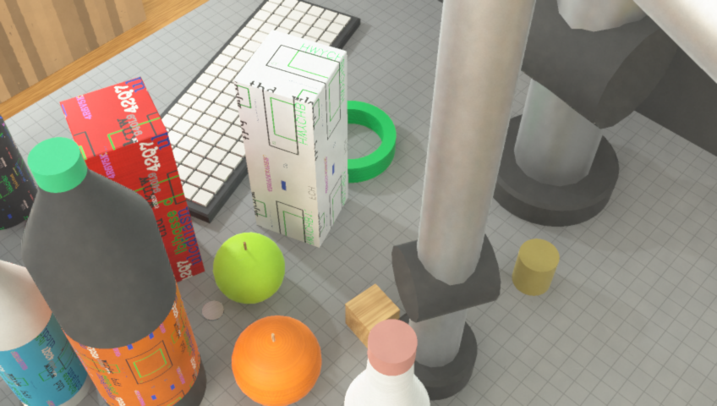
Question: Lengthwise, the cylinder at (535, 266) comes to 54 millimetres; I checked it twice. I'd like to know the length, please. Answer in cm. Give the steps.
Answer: Physical size = 5.4 cm (given)
No estimate is needed, so the answer is 5.4 cm.
